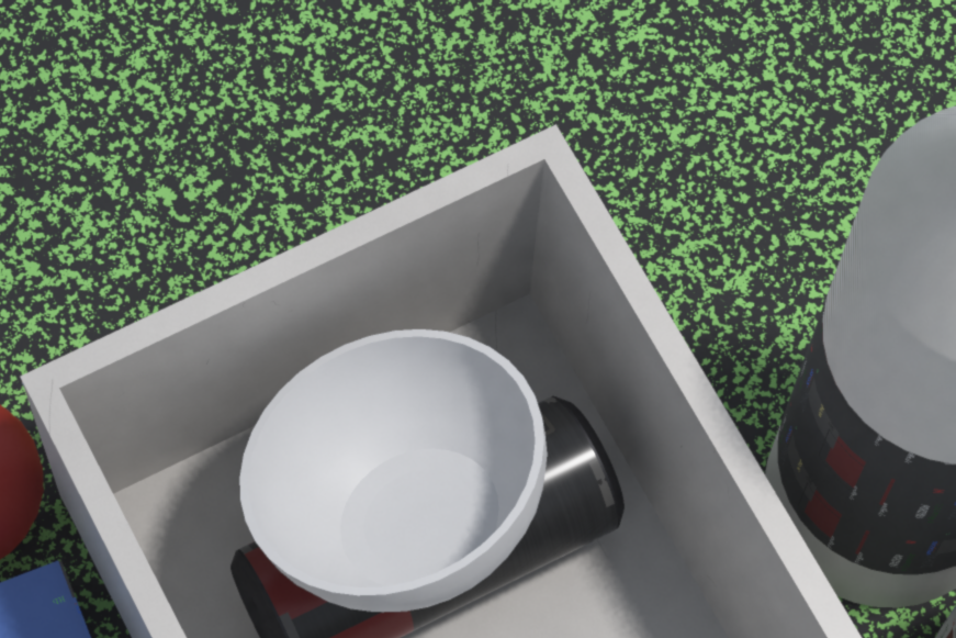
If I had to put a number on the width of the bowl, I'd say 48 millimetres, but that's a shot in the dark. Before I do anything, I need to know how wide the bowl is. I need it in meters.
0.105
